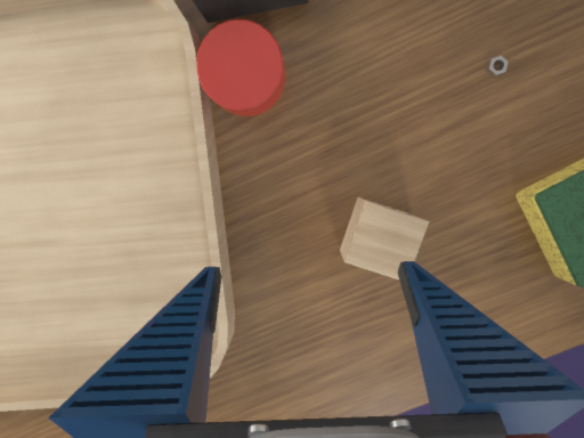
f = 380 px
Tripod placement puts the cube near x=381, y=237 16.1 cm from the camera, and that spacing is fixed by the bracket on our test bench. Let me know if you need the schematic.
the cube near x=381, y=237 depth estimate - 16.1 cm
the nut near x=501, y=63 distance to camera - 17.5 cm
